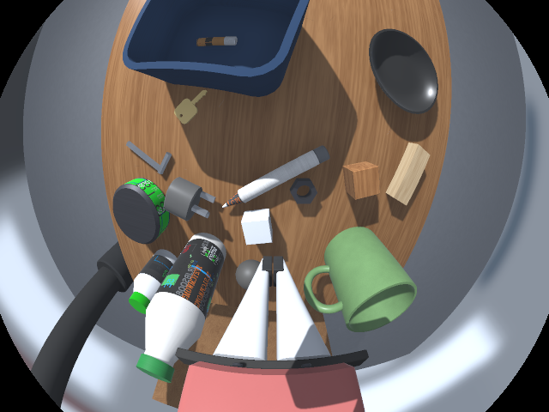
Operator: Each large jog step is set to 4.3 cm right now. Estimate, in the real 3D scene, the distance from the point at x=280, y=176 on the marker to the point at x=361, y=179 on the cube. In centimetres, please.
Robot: 8.4 cm
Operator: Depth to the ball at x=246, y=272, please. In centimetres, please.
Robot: 21.3 cm
